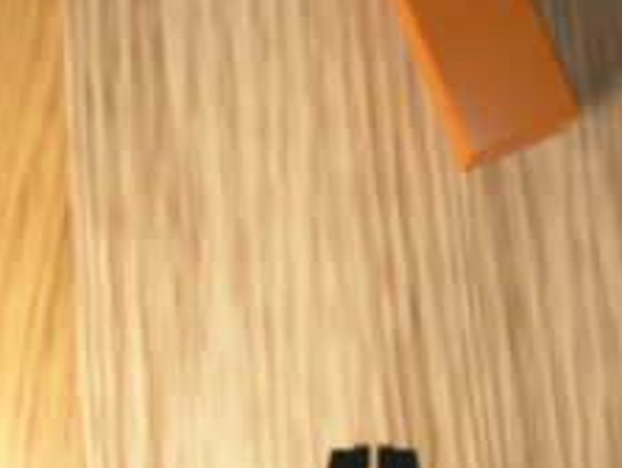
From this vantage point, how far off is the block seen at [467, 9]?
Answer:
369 millimeters.
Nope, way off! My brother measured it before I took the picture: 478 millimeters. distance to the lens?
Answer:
478 millimeters.
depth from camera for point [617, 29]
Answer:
540 millimeters.
